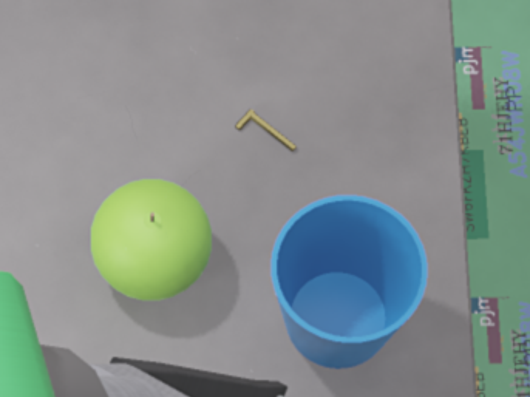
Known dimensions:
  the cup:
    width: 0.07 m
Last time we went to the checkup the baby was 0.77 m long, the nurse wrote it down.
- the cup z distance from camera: 1.41 m
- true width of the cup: 0.07 m
